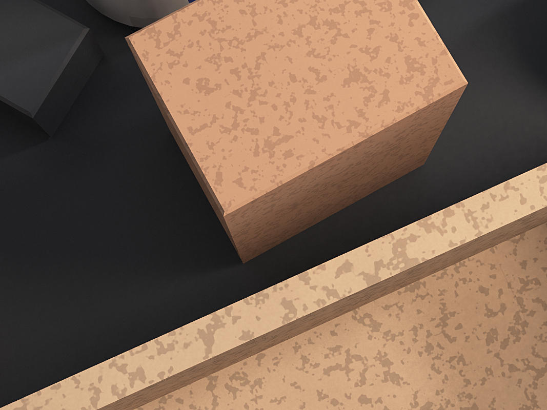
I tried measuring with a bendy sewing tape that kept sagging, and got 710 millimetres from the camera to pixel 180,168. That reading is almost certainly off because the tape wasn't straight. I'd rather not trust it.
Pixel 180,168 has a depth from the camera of 340 millimetres.
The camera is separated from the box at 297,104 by 249 millimetres.
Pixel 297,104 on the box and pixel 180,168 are 100 millimetres apart.
